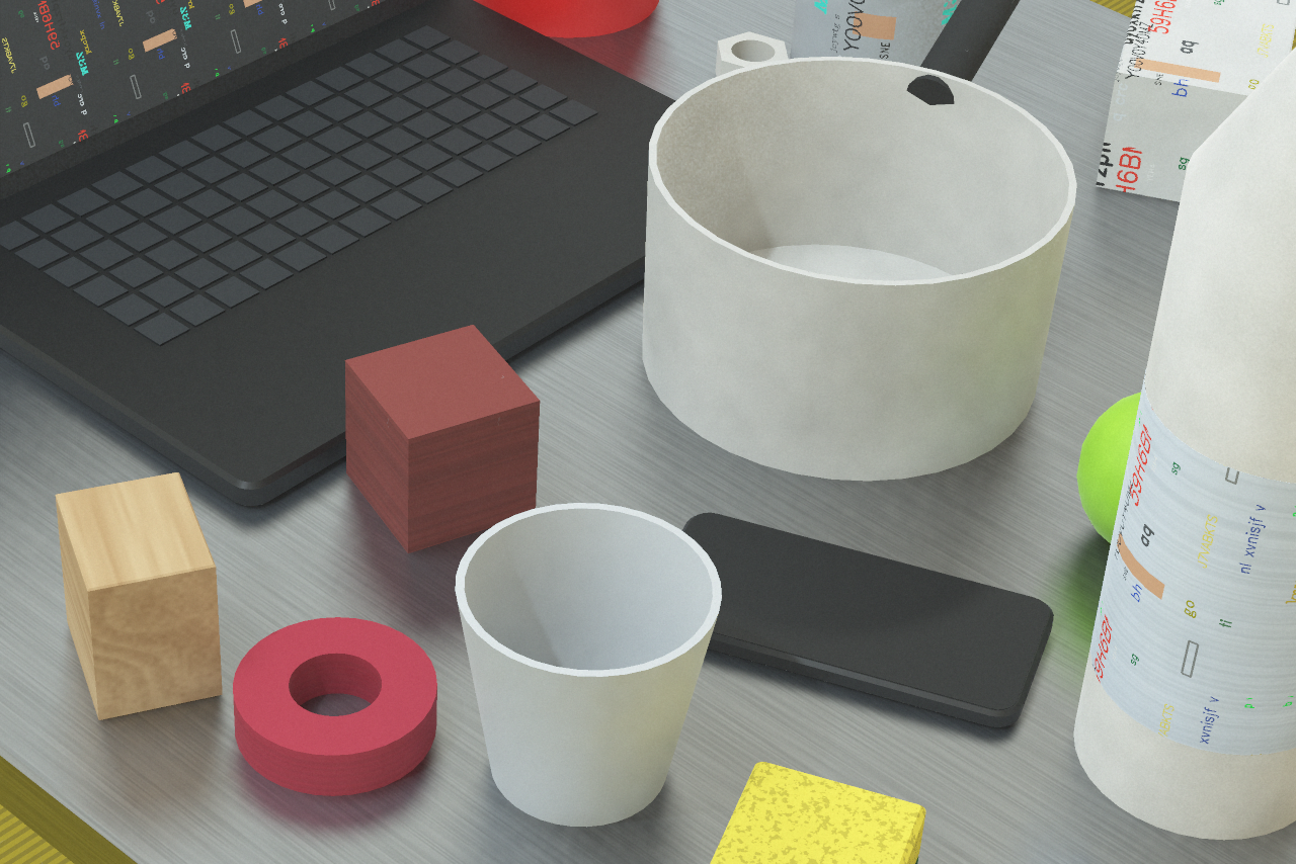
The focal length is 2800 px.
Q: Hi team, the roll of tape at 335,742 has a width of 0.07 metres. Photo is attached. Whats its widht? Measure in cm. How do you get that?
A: Physical span = 7.0 cm (your figure)
There's nothing to calculate: the width is 7.0 cm.
